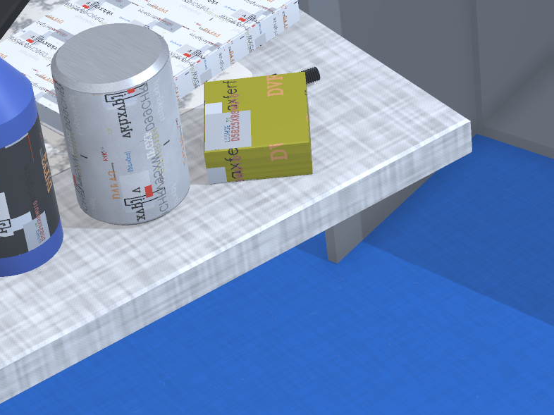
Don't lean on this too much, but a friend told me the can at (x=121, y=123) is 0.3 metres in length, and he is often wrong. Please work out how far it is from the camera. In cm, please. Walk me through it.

Real size ~ 12.7 cm
Edges: (102, 24), (142, 223)
Apparent size = sqrt((142 - 102)**2 + (223 - 24)**2) = 203 px
Focal length ~ 2160 px
Depth = focal length * real size / apparent size = 2160 * 12.7 / 203 = 135.1 cm
